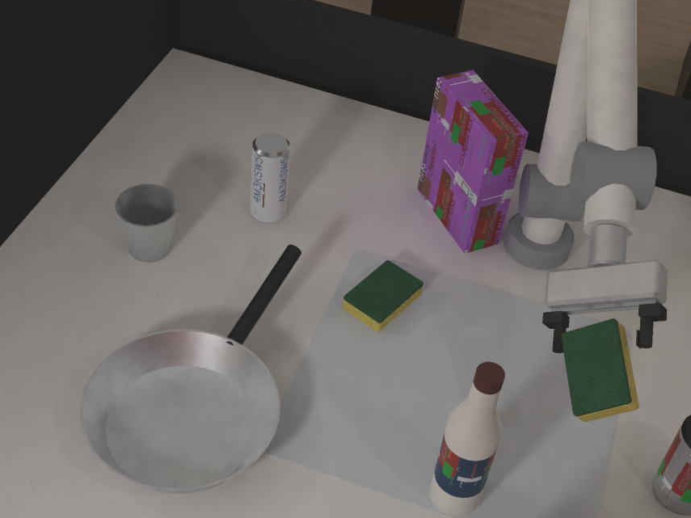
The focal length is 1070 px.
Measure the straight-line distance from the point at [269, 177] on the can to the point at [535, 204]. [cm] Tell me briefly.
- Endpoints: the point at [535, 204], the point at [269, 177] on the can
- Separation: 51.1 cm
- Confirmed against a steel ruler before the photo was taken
That's given as 51.1 cm.
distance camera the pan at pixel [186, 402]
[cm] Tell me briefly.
Depth: 184.2 cm.
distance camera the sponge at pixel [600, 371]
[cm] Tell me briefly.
That's 162 cm.
